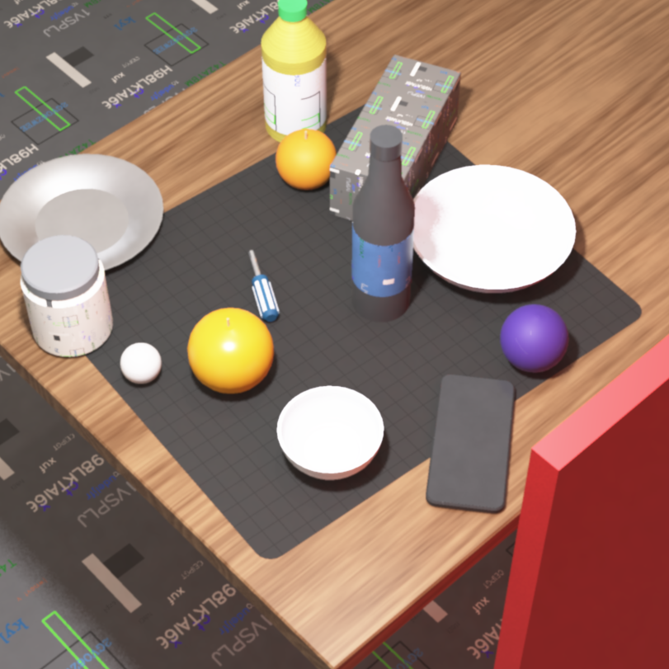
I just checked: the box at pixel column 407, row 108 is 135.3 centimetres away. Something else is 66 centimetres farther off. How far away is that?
201.3 centimetres
